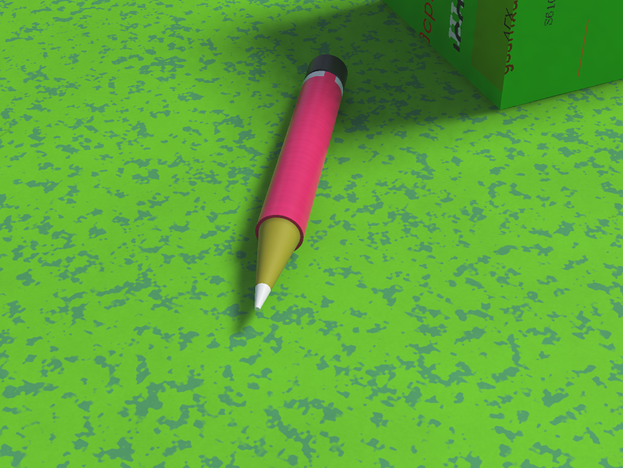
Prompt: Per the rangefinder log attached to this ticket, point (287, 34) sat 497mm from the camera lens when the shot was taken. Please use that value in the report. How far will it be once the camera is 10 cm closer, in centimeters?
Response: That would be 39.7 cm.

